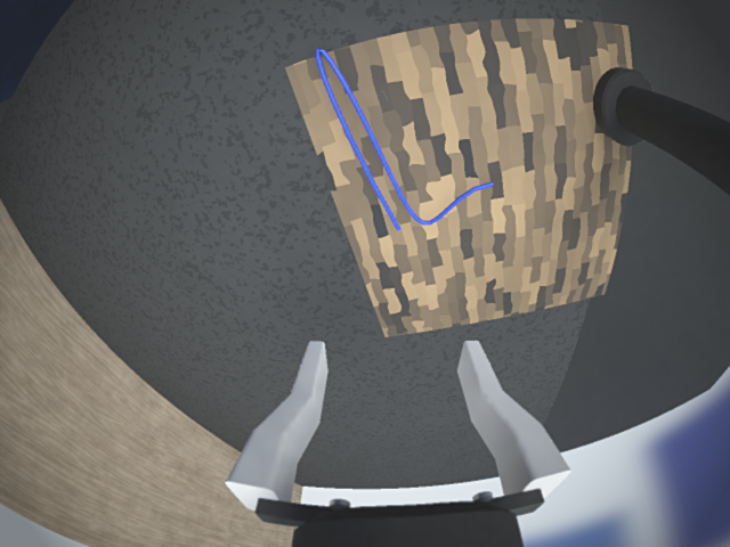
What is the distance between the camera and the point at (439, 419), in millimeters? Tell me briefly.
666 mm.
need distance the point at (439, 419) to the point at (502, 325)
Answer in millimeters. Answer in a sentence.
I get 351 mm.
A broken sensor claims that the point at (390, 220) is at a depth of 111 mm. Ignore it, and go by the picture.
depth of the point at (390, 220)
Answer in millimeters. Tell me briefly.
About 344 mm.
